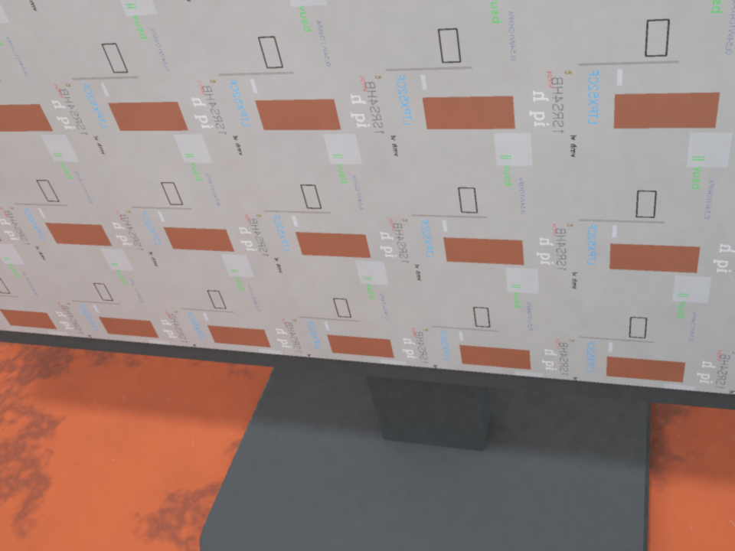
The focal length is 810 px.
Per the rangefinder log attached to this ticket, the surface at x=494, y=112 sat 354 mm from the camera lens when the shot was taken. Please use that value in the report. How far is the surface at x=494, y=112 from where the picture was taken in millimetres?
354 mm, as you mentioned.
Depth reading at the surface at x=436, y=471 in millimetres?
Depth: 551 mm.
